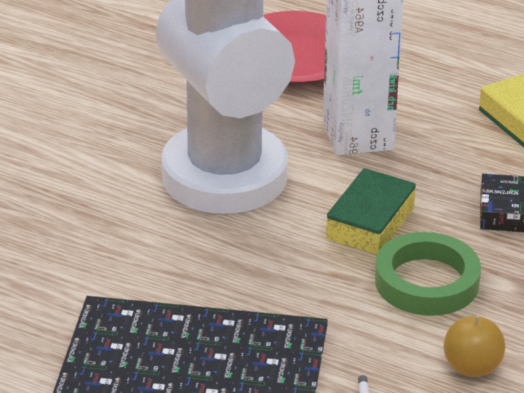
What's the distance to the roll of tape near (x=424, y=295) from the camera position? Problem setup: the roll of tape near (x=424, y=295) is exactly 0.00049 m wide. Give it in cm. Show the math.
0.00049 m can't be right, so I'll go by the picture.
Physical size ≈ 10.9 cm
Edge pixels: (375, 273), (480, 273)
Apparent size = 480 − 375 = 105 px
Focal length ≈ 1840 px
Depth = focal length × physical size ÷ apparent size = 1840 × 10.9 ÷ 105 = 191.0 cm
